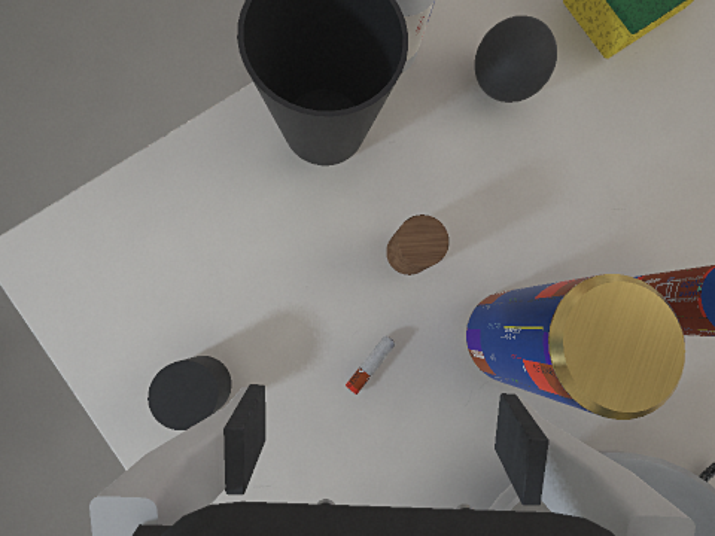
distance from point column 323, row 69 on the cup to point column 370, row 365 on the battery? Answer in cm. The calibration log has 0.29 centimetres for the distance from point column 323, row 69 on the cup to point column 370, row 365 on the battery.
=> I think there's been a mix-up: it looks like 20.9 centimetres, not 0.29 centimetres.
